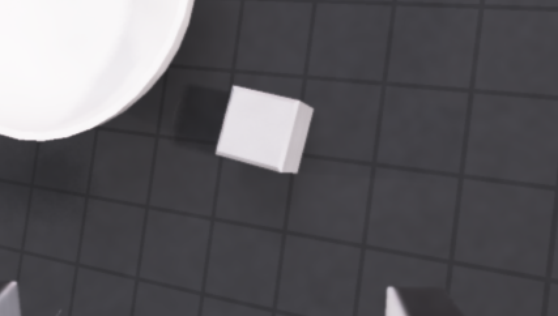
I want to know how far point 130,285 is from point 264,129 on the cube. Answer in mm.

100

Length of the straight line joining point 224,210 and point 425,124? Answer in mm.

89

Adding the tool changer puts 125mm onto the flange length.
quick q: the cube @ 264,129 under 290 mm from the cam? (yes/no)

yes

